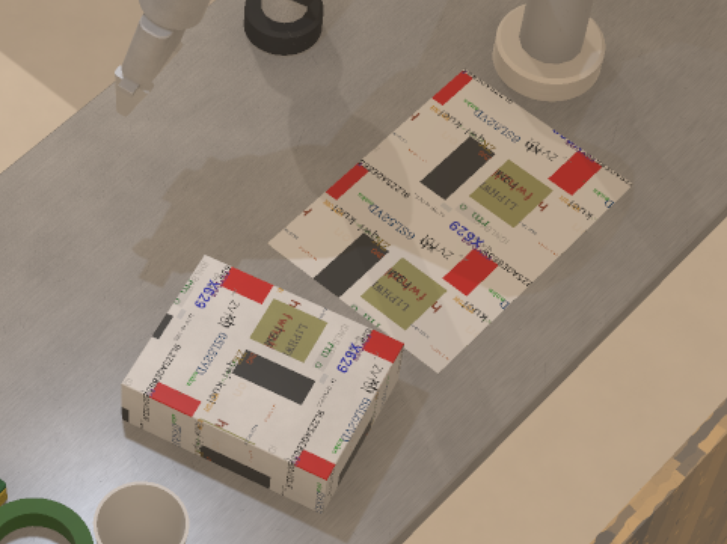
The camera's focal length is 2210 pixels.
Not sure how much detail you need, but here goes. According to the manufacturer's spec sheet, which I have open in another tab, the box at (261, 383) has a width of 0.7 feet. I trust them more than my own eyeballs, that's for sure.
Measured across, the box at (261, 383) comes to 0.7 feet.
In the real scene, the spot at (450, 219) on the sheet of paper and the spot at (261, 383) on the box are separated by 1 foot, point to point.
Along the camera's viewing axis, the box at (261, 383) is 6.5 feet out.
